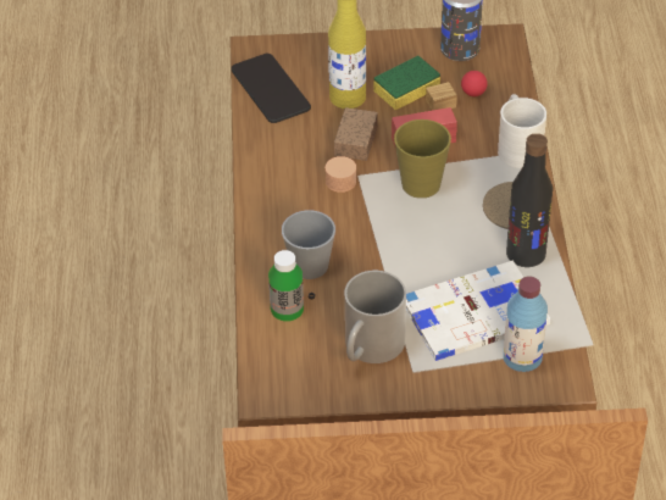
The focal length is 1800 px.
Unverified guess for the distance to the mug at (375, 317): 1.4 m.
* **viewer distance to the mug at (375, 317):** 2.5 m
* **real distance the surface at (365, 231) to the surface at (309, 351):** 0.25 m
